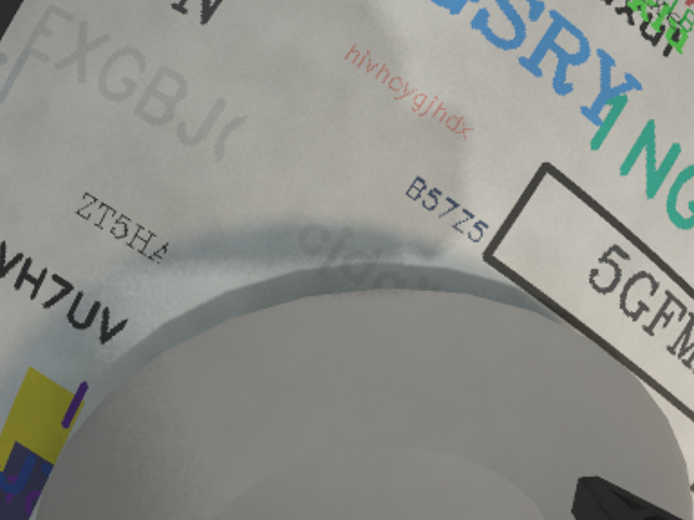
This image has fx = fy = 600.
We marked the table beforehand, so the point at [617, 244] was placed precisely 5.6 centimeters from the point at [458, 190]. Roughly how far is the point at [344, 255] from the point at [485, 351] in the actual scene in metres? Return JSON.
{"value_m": 0.049}
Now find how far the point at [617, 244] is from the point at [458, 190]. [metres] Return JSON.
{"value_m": 0.056}
